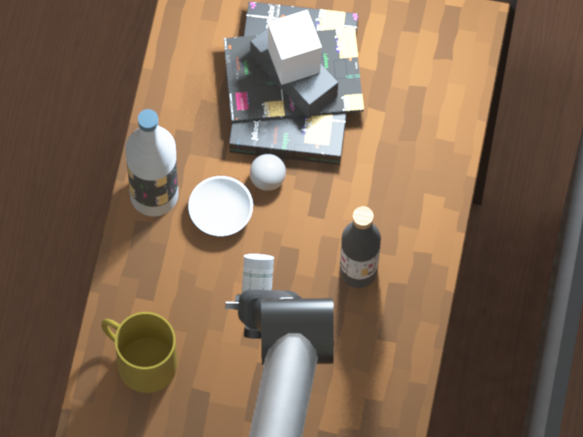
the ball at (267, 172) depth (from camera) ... 5 metres
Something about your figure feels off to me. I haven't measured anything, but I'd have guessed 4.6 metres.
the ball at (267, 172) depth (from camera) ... 5 metres
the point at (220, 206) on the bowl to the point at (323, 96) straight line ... 0.2 metres
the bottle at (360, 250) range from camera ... 4.8 metres
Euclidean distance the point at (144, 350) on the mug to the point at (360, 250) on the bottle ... 0.4 metres
